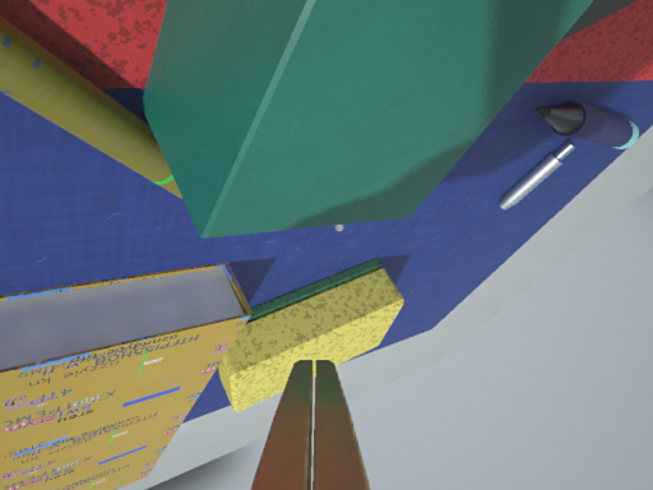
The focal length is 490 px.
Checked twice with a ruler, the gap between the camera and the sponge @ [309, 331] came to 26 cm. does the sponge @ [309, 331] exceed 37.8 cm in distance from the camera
no
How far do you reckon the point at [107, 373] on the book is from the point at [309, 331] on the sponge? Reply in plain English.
10.7 cm
